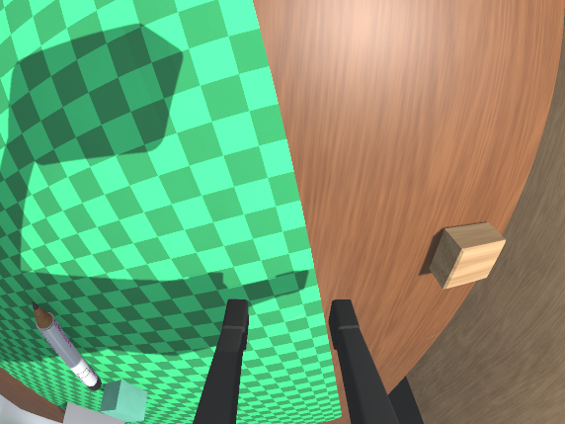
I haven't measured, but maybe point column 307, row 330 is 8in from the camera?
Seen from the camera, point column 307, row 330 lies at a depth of 7in.
